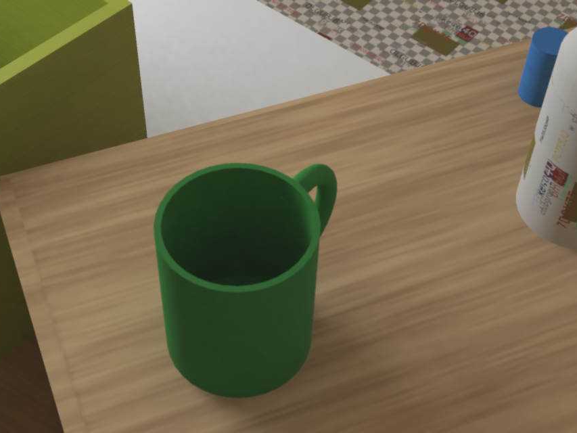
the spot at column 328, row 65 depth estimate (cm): 89.8
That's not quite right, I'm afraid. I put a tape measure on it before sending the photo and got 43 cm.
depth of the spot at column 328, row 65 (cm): 43
